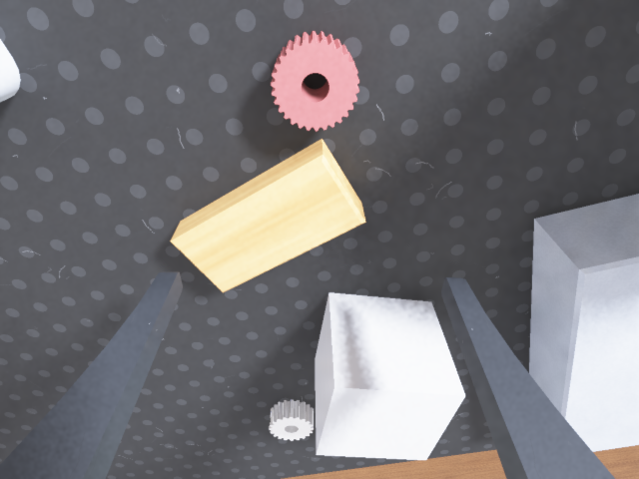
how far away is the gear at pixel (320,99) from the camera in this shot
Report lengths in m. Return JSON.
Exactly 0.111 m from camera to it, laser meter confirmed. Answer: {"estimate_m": 0.111}
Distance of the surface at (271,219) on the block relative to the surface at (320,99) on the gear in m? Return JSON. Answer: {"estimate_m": 0.042}
